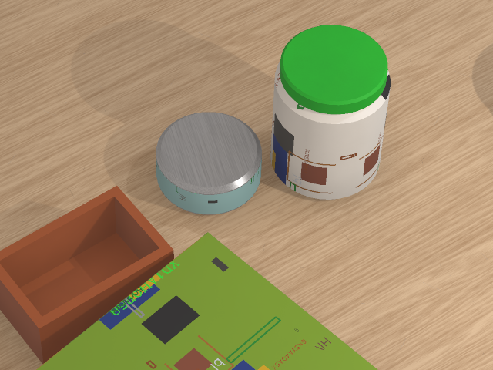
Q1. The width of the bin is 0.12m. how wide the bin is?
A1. 0.12m.

